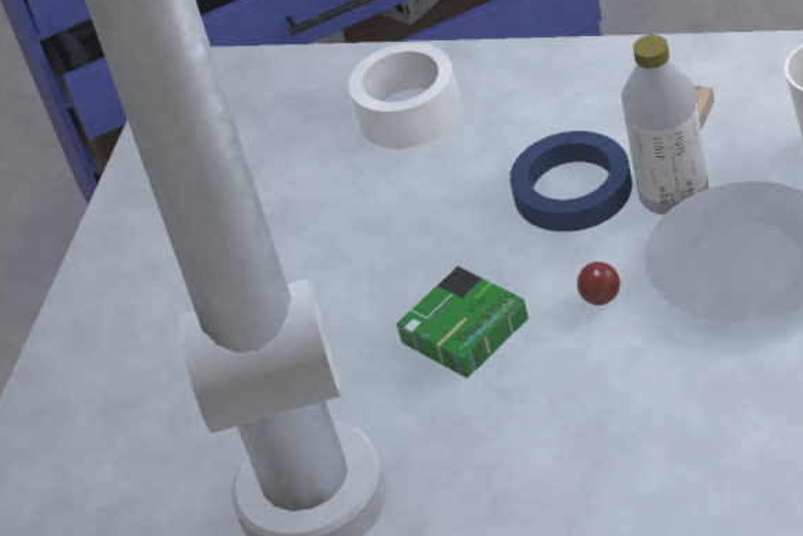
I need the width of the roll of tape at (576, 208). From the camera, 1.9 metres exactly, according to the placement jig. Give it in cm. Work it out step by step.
Depth = 190.0 cm, as given
Opposite edges: (514, 195), (629, 166)
Apparent span = √((629 − 514)² + (195 − 166)²) = 119 px
Focal length ≈ 2020 px
Actual span = depth × apparent span ÷ focal length = 190.0 × 119 ÷ 2020 = 11.2 cm
